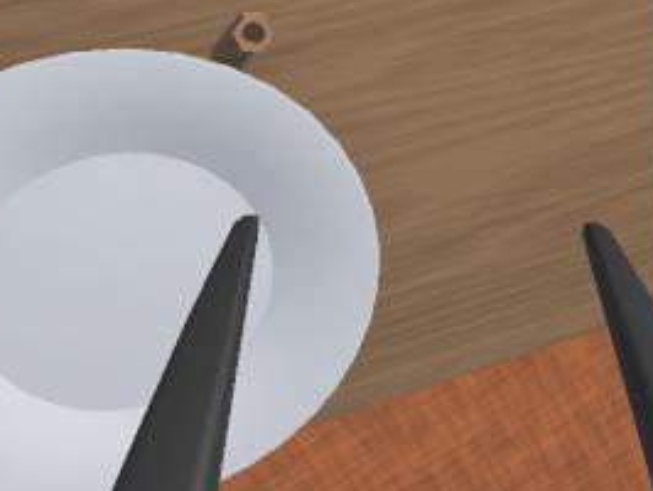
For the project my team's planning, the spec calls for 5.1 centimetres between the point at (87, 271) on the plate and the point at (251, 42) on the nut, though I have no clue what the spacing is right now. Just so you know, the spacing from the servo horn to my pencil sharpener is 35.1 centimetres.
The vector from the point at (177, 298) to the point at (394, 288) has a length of 11.8 centimetres.
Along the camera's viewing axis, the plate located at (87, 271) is 38.4 centimetres out.
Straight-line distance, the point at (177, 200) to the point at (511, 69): 18.1 centimetres.
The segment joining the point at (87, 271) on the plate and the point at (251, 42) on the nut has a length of 13.5 centimetres.
